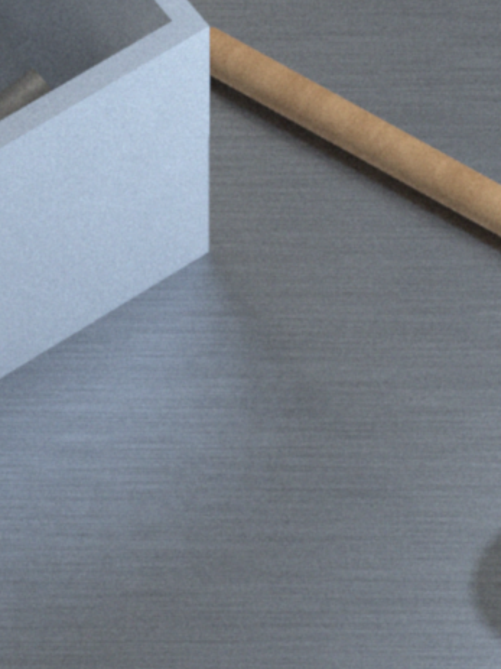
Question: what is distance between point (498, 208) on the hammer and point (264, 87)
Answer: 0.15 m

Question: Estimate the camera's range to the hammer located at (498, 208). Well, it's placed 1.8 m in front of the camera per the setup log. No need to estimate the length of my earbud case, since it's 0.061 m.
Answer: 1.8 m

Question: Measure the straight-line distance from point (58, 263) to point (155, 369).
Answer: 0.1 m

